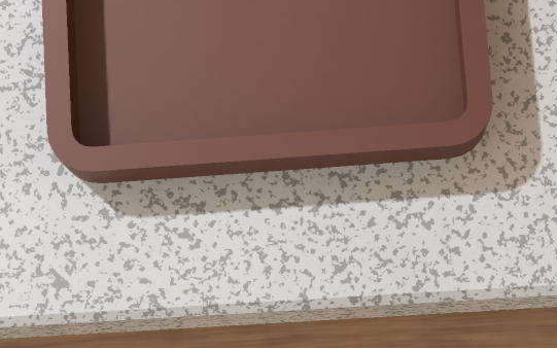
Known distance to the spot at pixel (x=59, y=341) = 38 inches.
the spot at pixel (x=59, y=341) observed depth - 38 inches
